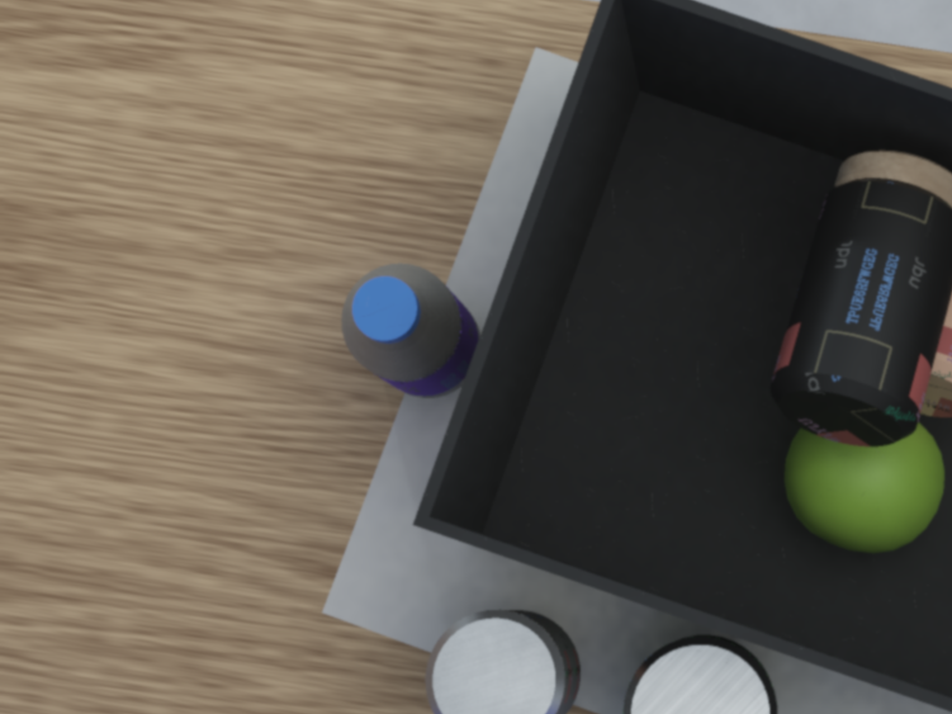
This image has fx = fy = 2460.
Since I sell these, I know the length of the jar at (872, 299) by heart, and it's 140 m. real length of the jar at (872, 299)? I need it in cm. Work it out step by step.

140 m can't be right, so I'll go by the picture.
Distance from the camera ≈ 116.5 cm
Endpoints: (833, 441), (914, 156)
Span in the image = √((914 − 833)² + (441 − 156)²) = 296 px
Real span = distance from the camera × span in the image / focal length = 116.5 × 296 / 2460 = 14.0 cm
